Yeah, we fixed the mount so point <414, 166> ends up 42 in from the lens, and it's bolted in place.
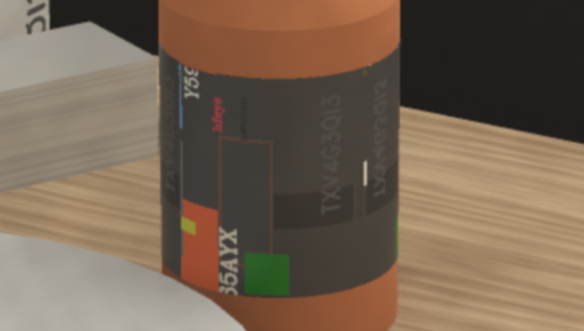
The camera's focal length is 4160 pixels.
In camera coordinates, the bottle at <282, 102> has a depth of 36.7 in.
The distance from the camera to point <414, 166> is 42 in.
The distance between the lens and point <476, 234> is 40.3 in.
